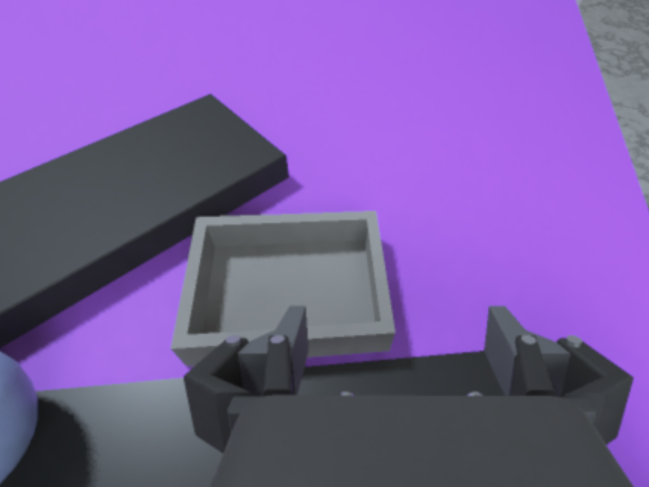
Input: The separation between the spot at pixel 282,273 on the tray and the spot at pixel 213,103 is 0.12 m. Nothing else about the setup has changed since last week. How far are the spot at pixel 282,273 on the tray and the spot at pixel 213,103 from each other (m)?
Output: I'll go with the given 0.12 m.
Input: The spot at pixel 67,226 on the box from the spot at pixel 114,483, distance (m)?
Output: It comes to 0.108 m.
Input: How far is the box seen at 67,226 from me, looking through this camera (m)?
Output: That's 0.188 m.
